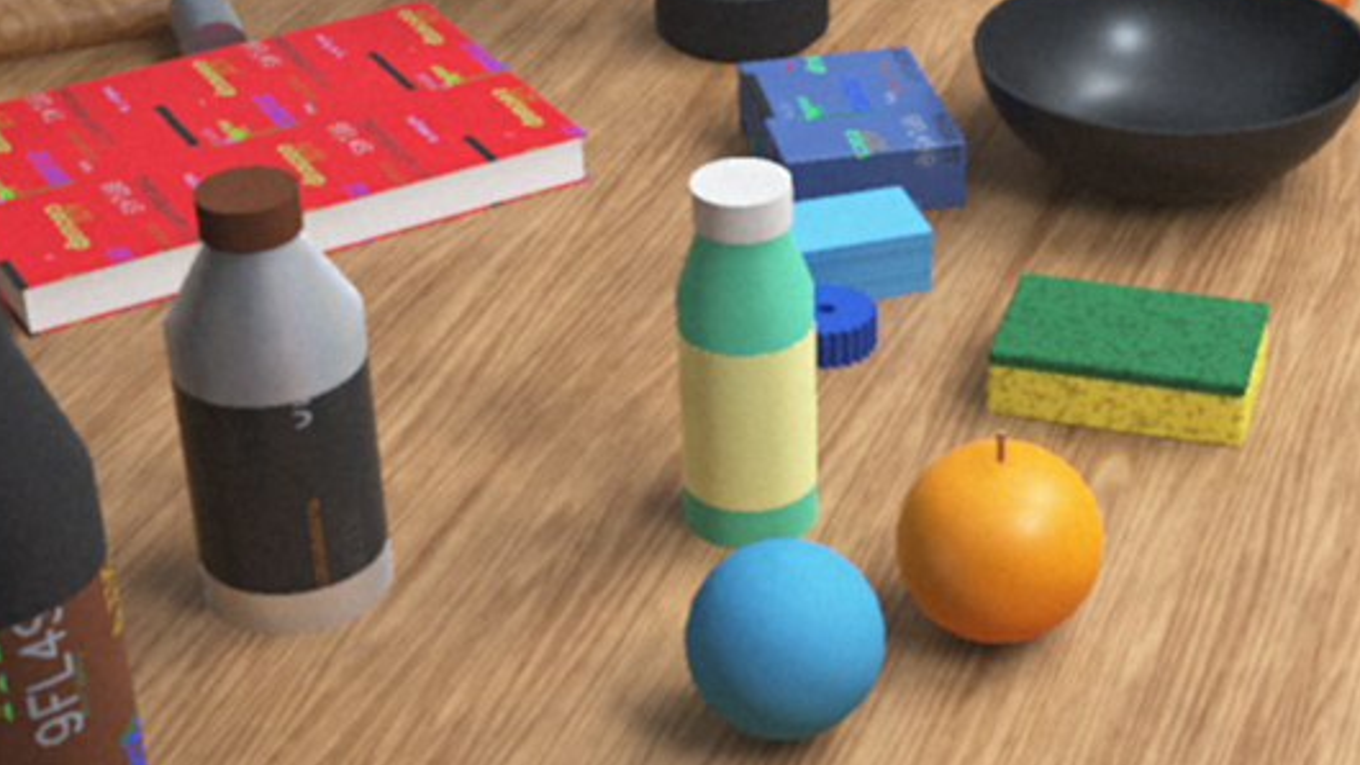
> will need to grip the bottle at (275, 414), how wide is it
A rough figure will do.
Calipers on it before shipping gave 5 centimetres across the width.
5 centimetres
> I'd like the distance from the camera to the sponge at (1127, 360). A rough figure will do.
The depth is 82 centimetres.
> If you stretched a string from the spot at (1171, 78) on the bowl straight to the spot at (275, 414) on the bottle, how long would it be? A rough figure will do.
42 centimetres
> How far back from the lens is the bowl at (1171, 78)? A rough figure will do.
It's 101 centimetres away.
